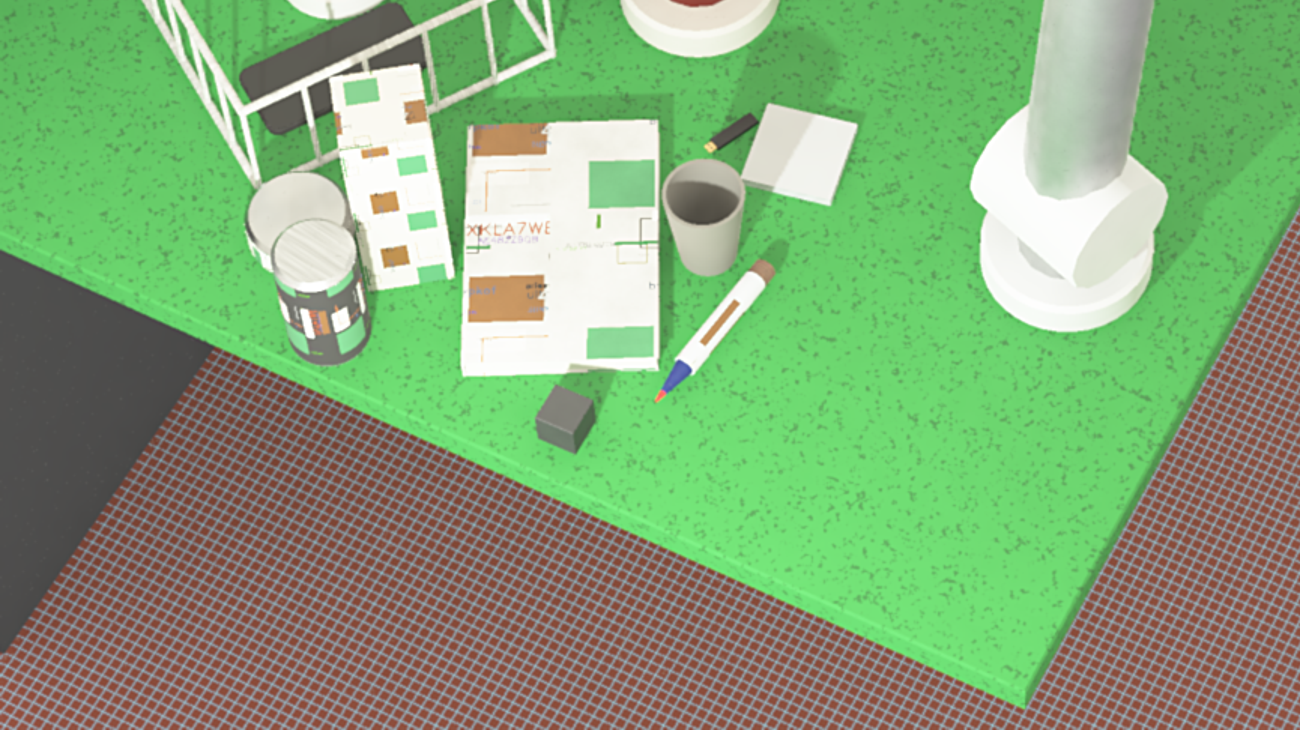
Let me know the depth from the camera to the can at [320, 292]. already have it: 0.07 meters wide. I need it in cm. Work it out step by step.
True size = 7.0 cm (from the question)
Edge pixels: (279, 302), (363, 282)
Size in pixels = sqrt((363 - 279)**2 + (302 - 282)**2) = 86 px
Focal length ~ 4570 px
Distance from the camera = focal length * true size / size in pixels = 4570 * 7.0 / 86 = 372.0 cm
